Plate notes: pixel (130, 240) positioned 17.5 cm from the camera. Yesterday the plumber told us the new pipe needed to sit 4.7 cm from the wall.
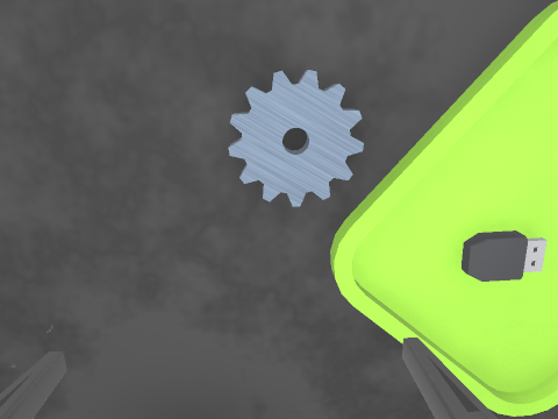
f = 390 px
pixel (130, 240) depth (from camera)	17.5 cm
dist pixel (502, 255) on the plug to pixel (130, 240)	16.4 cm
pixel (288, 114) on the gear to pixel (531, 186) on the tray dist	10.9 cm
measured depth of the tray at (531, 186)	16.9 cm
